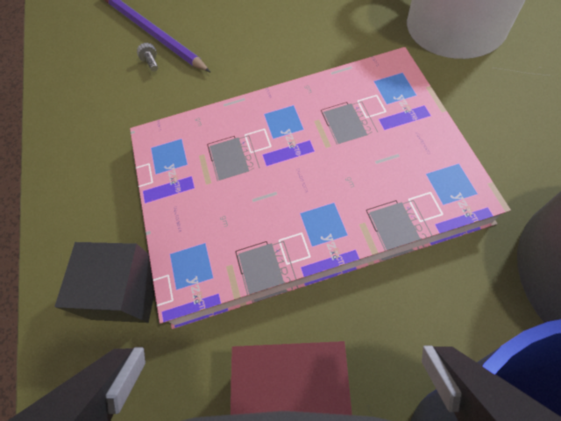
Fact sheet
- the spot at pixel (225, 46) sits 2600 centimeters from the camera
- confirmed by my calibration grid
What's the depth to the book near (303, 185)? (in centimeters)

About 22.9 centimeters

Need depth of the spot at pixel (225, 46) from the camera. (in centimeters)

It looks closer to 31.4 centimeters, so I'd double-check that 2600 centimeters.

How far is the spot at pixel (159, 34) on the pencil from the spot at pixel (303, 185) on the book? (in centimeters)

About 19 centimeters

